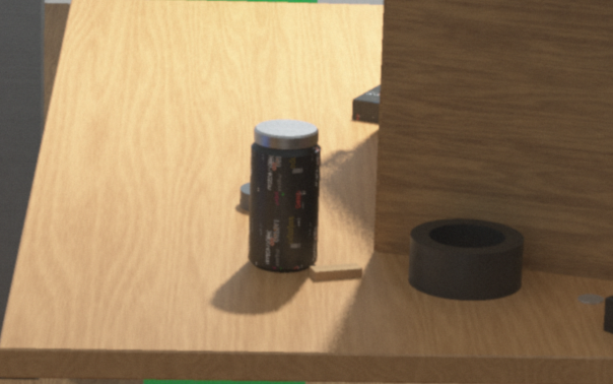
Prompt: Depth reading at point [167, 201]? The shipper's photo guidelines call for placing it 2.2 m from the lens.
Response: 3 m

